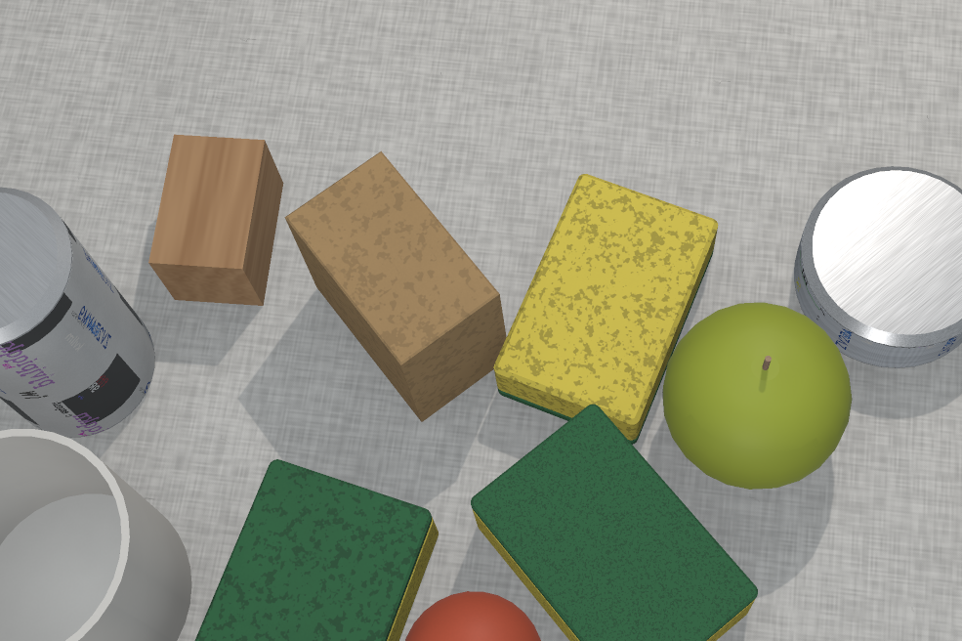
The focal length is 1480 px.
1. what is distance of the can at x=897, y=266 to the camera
0.633m
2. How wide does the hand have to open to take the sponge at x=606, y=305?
0.068m
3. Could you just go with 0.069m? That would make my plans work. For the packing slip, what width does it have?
0.068m
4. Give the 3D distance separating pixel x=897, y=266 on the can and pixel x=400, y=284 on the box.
0.212m
